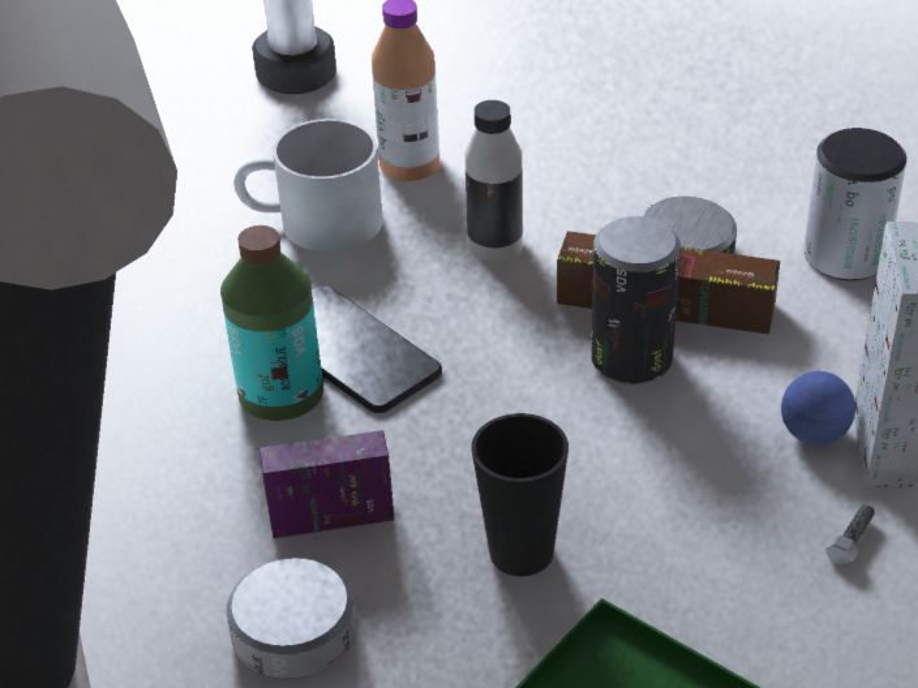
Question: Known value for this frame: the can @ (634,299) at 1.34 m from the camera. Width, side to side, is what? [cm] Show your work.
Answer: Distance ≈ 134.0 cm (as stated)
Edge pixels: (592, 299), (675, 301)
Size in the image = √((675 - 592)² + (301 - 299)²) = 83 px
Focal length ≈ 1740 px
True size = distance × size in the image / focal length = 134.0 × 83 / 1740 = 6.4 cm
